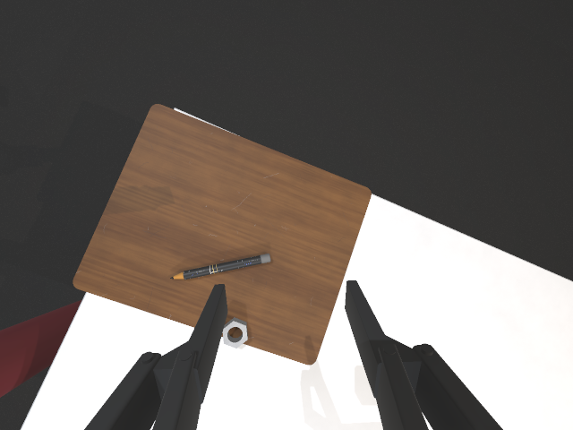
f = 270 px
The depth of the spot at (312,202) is 41.5 cm.
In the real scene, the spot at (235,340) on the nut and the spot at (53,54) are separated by 130.6 cm, point to point.
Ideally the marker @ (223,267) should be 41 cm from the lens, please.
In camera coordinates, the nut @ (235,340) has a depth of 37.6 cm.
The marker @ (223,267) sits 38 cm from the camera.
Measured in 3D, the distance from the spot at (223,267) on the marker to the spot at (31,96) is 118.4 cm.
